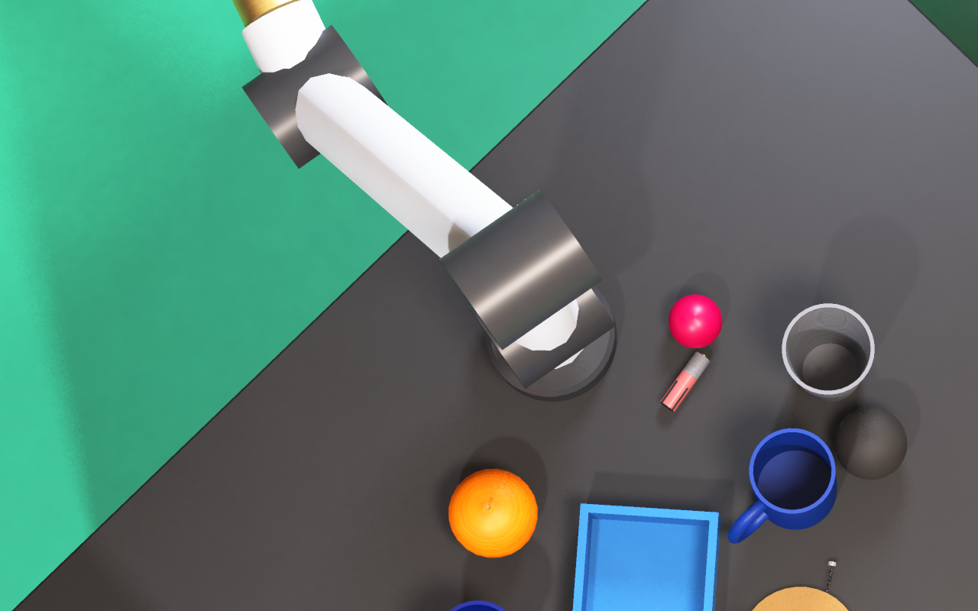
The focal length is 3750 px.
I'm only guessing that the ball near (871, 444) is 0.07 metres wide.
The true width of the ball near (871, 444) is 0.06 metres.
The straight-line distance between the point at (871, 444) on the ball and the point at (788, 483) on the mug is 0.09 metres.
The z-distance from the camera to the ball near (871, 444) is 2.91 metres.
